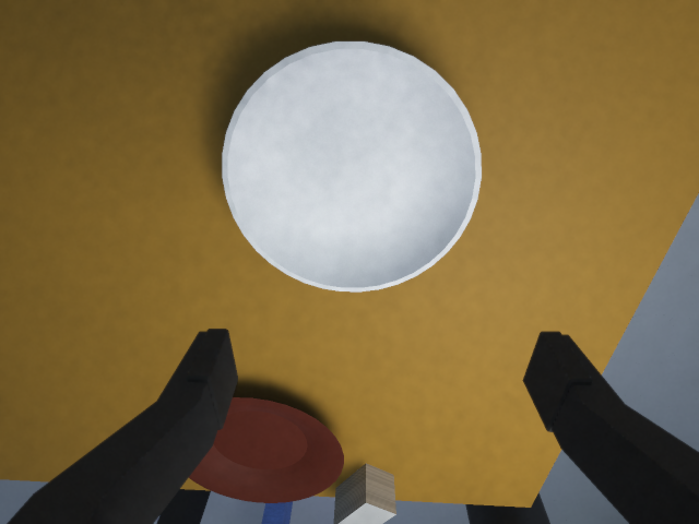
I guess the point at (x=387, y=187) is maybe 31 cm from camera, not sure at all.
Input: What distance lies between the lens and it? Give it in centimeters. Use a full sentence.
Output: The camera is separated from the point at (x=387, y=187) by 22.5 cm.
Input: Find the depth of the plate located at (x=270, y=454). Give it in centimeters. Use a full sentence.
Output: The z-distance from the camera to the plate located at (x=270, y=454) is 36.7 cm.
